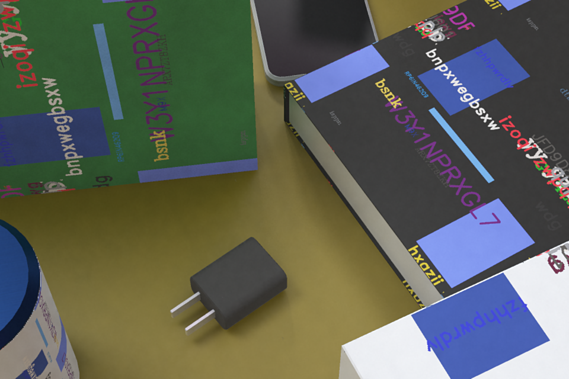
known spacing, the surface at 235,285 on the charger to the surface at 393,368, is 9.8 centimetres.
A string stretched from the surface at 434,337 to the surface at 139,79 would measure 16 centimetres.
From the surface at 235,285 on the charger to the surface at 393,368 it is 9.8 centimetres.
